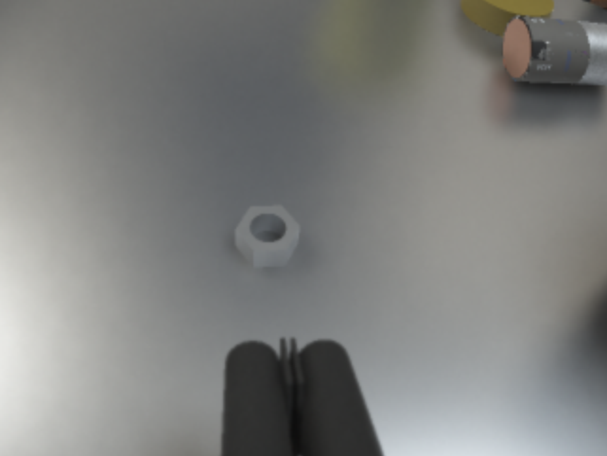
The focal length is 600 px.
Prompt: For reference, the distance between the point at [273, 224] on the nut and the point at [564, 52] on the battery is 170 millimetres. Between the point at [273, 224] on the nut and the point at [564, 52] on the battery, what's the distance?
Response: Straight line: 170 millimetres.

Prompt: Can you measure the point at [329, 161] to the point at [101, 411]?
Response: It comes to 131 millimetres.

